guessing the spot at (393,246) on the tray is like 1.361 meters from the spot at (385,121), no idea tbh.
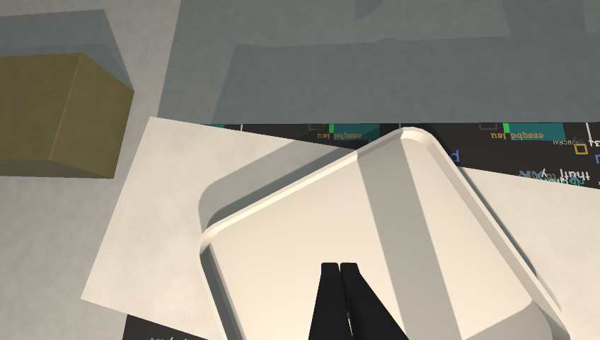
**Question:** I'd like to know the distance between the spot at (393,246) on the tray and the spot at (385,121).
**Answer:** 1.01 meters

